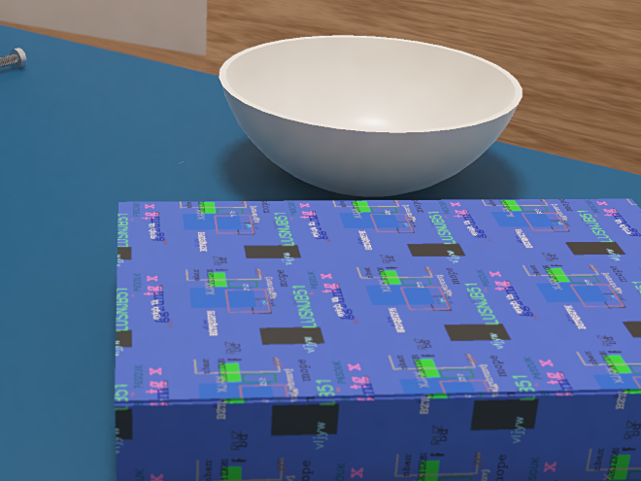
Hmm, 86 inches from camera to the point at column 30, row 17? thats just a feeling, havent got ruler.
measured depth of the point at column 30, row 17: 144.6 inches
